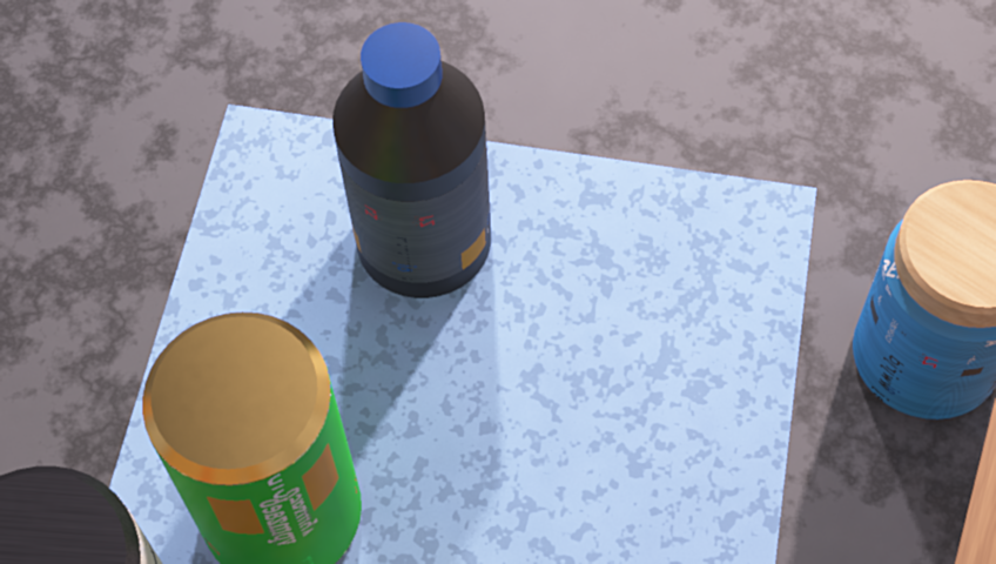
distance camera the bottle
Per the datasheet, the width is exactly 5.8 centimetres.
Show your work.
Actual span = 5.8 cm (your figure)
Opposite edges: (340, 166), (486, 154)
Apparent span = √((486 − 340)² + (166 − 154)²) = 146 px
Focal length ≈ 1650 px
Distance from the camera = focal length × actual span / apparent span = 1650 × 5.8 / 146 = 65.5 cm
